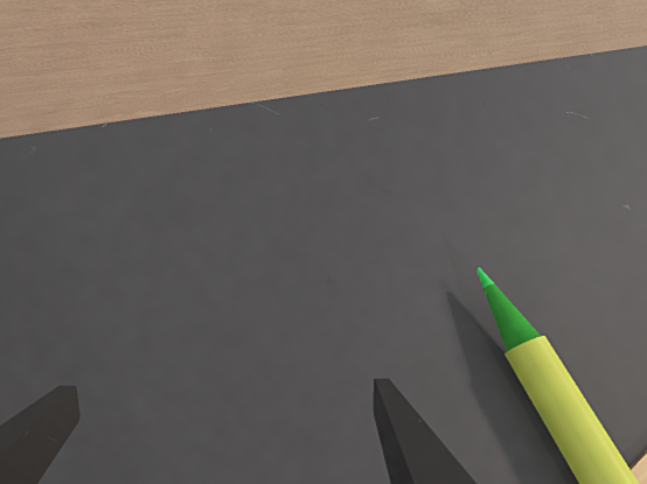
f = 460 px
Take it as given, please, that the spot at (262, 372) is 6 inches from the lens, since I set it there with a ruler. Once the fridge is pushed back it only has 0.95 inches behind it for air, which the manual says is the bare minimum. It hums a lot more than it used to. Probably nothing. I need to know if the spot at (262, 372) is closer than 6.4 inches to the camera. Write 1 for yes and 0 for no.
1

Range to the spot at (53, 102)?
45.2 inches.

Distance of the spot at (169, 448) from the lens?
5.3 inches.

